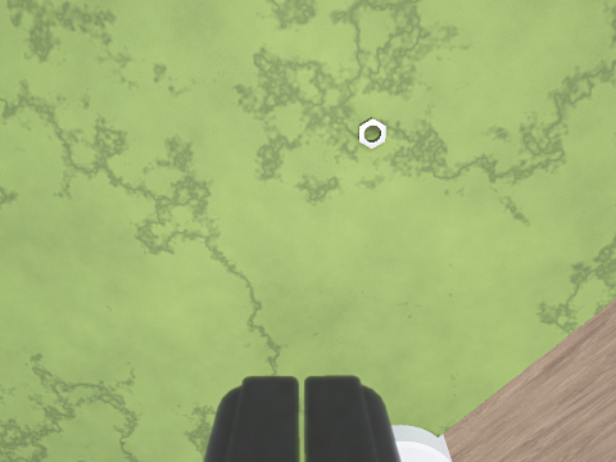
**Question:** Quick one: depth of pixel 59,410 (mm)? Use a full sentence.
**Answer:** The z-distance from the camera to pixel 59,410 is 392 mm.

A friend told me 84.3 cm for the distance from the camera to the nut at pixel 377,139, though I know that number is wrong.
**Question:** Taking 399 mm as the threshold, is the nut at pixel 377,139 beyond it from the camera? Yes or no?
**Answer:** No

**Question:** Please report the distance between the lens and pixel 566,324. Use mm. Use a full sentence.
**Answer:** Relative to the camera, pixel 566,324 sits at a depth of 351 mm.

